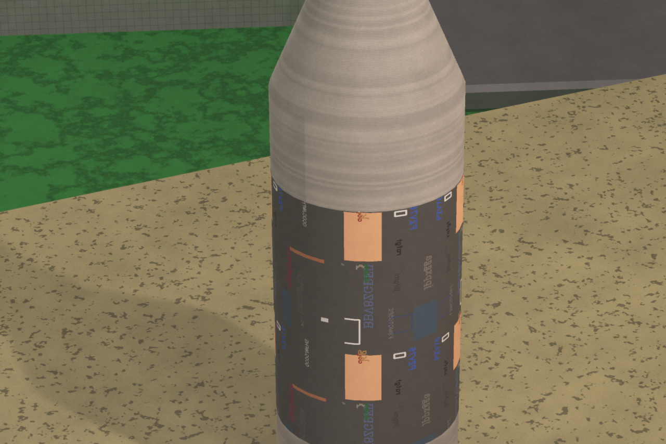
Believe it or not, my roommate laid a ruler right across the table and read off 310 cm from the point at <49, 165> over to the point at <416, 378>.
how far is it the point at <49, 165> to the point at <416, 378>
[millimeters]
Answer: It comes to 3100 millimeters.
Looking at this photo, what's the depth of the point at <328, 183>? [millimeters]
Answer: Depth: 1133 millimeters.
